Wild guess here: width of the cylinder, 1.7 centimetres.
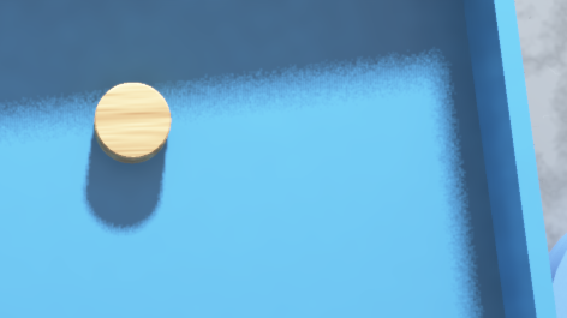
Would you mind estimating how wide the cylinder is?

~3.2 centimetres.

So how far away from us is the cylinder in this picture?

~112.1 centimetres.

